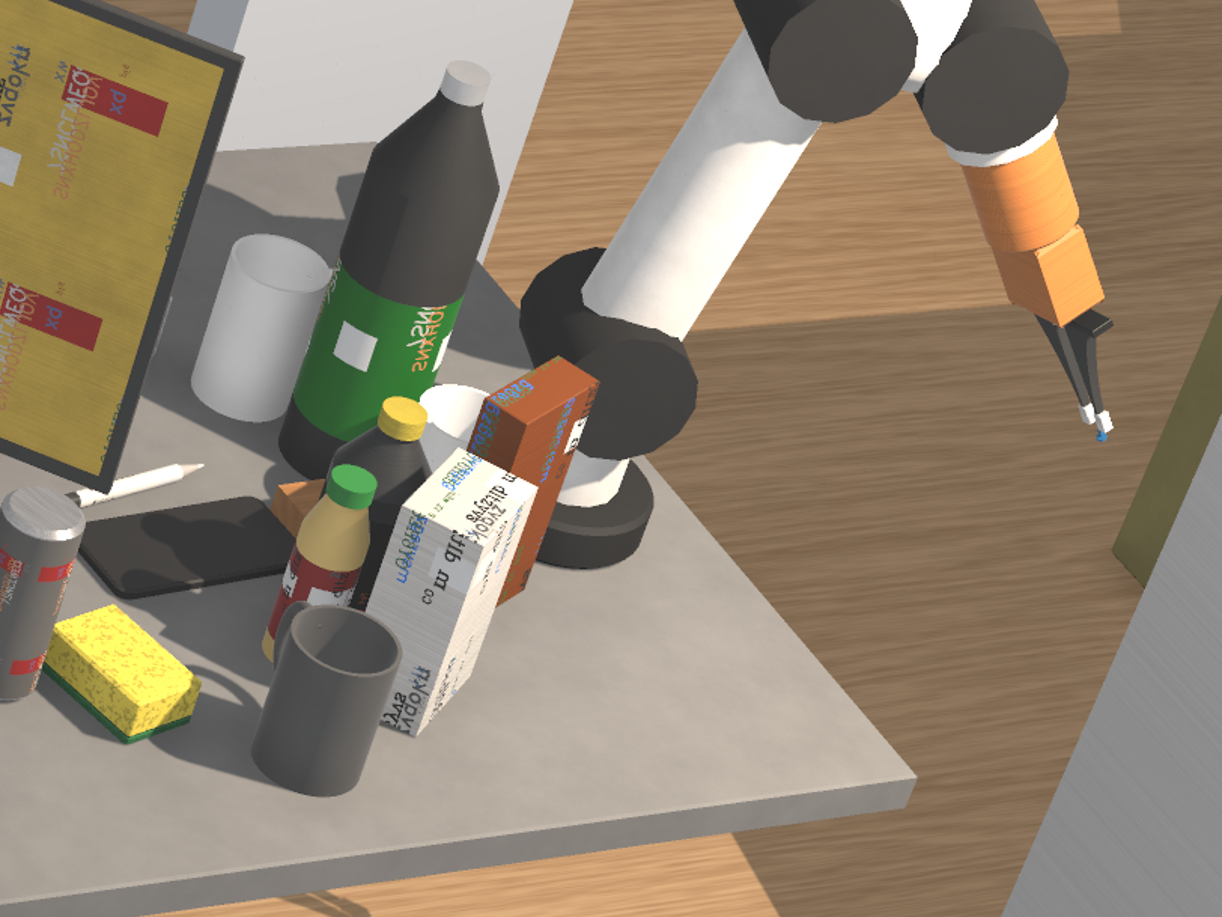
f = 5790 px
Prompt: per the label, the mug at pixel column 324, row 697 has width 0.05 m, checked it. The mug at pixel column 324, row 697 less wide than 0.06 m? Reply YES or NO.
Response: YES.

